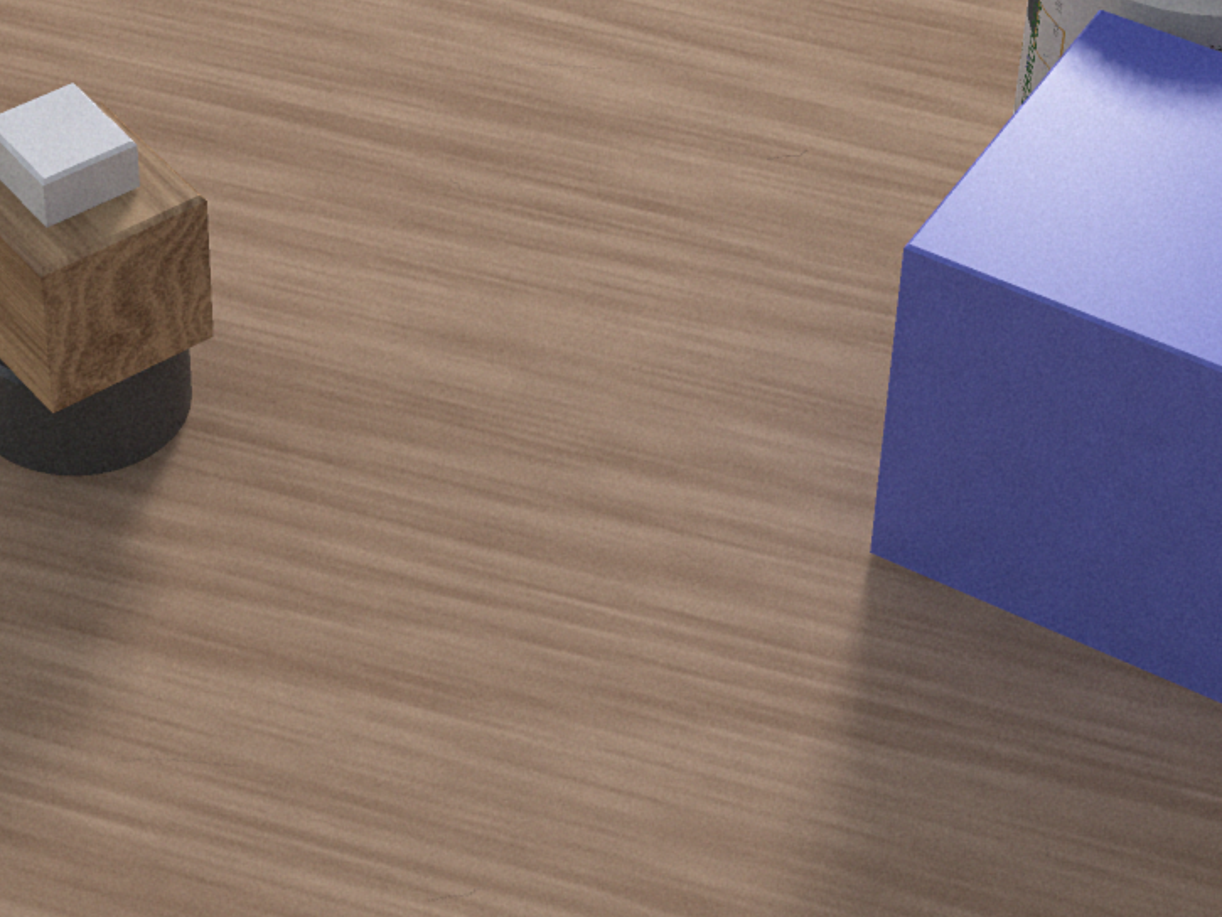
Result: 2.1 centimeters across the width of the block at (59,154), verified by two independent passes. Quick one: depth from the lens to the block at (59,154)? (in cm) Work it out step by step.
Physical size ≈ 2.1 cm (from the question)
Edge pixels: (1, 180), (120, 128)
Size in the image = √((120 - 1)² + (180 - 128)²) = 130 px
Focal length ≈ 3890 px
Depth = focal length × physical size / size in the image = 3890 × 2.1 / 130 = 62.8 cm
